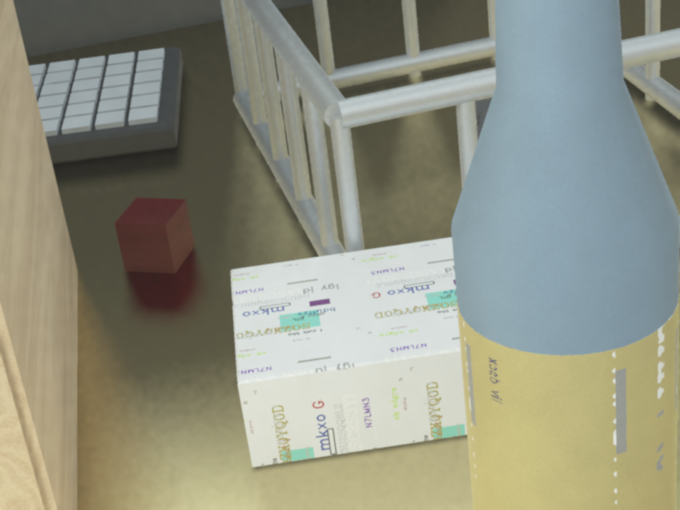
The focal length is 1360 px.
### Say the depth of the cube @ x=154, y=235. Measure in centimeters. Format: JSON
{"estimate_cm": 63.4}

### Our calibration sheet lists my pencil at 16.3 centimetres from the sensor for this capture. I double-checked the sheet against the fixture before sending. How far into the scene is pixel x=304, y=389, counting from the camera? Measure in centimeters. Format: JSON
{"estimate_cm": 49.2}

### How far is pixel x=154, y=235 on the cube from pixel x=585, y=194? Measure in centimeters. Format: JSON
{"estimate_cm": 33.6}

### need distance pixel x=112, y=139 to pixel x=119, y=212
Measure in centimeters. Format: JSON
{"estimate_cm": 7.1}

